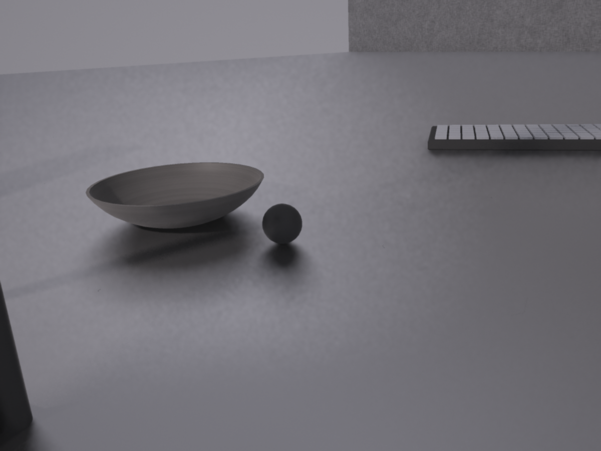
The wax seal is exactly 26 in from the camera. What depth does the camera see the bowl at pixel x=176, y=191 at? roughly 23.5 in
